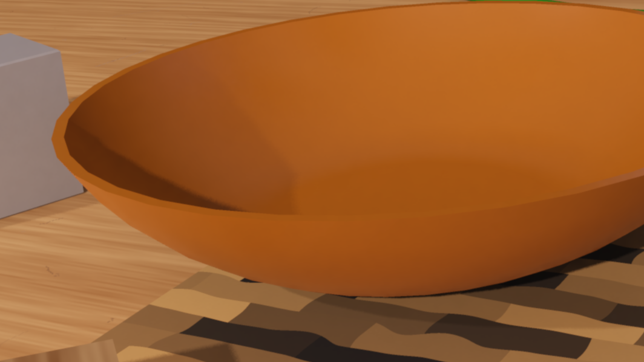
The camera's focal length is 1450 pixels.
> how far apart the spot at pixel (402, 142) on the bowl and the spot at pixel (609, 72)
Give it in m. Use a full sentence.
As the crow flies, the spot at pixel (402, 142) on the bowl to the spot at pixel (609, 72) is 0.06 m.
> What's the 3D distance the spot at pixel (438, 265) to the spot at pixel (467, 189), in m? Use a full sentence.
Measured point to point, the spot at pixel (438, 265) and the spot at pixel (467, 189) are 0.091 m apart.
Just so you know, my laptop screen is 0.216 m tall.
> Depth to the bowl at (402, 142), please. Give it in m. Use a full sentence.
Along the camera's viewing axis, the bowl at (402, 142) is 0.412 m out.
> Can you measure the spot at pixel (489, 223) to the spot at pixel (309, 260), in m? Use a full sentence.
The vector from the spot at pixel (489, 223) to the spot at pixel (309, 260) has a length of 0.037 m.
